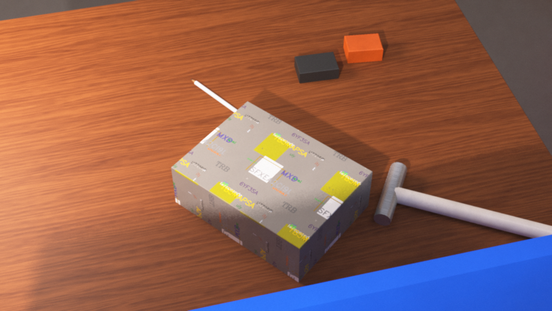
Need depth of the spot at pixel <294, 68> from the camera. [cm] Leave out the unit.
154.3

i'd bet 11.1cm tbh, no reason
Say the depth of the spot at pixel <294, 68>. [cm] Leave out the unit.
154.3

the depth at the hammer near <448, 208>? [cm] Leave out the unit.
129.9

